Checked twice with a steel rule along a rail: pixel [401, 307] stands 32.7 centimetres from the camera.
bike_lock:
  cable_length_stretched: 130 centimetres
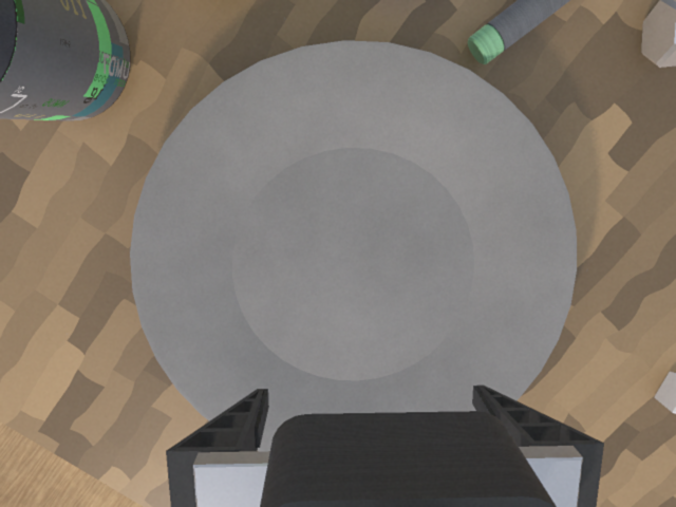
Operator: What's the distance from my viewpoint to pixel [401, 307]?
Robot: 32.7 centimetres
